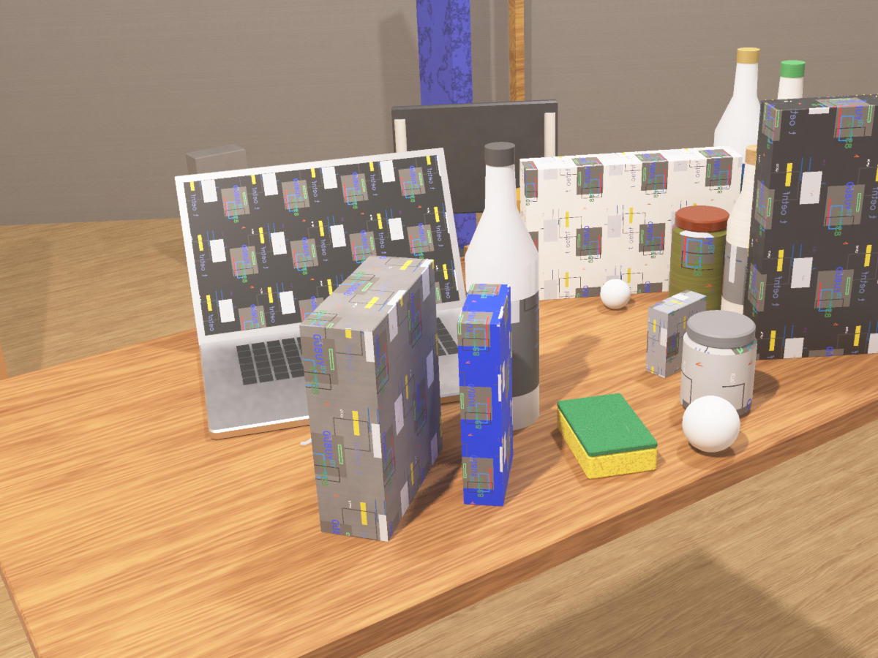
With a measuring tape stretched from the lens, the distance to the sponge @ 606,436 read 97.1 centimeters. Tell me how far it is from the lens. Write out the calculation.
Depth = 97.1 cm (given)
So the depth is 97.1 cm.
